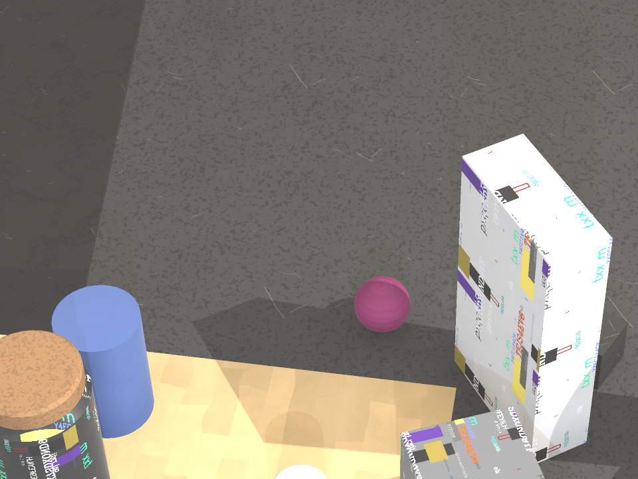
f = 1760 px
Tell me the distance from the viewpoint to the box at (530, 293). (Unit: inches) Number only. 38.7
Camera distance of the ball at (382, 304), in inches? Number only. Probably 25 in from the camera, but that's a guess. 44.5
